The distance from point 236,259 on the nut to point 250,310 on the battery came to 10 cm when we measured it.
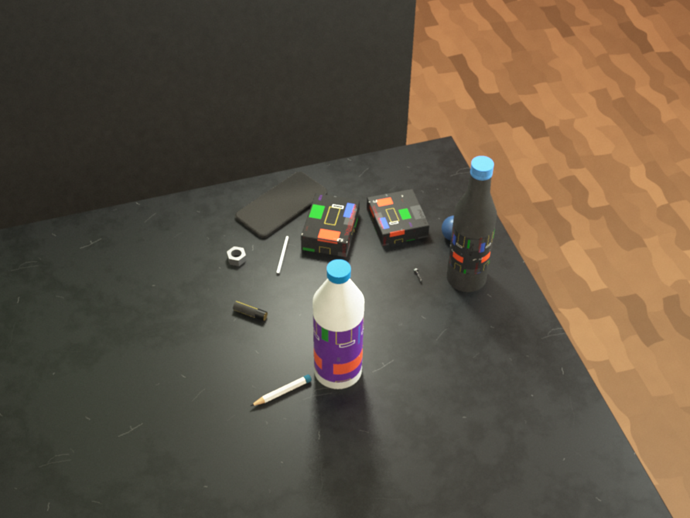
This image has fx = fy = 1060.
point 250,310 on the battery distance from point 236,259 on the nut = 10 cm
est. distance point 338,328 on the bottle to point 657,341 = 143 cm
